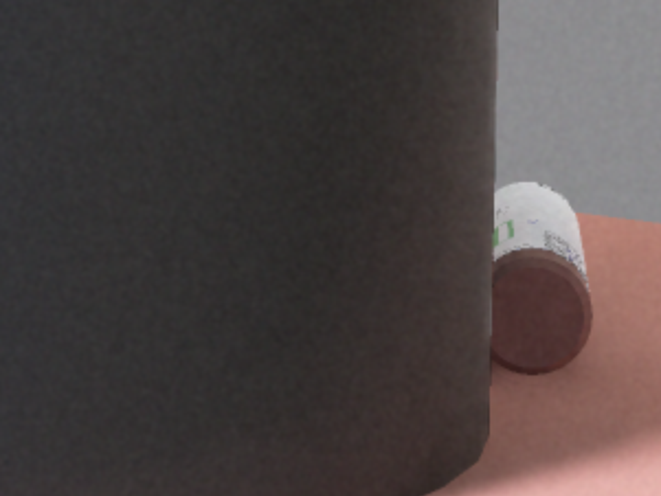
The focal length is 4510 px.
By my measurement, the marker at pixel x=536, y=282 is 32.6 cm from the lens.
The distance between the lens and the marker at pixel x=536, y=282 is 32.6 cm.
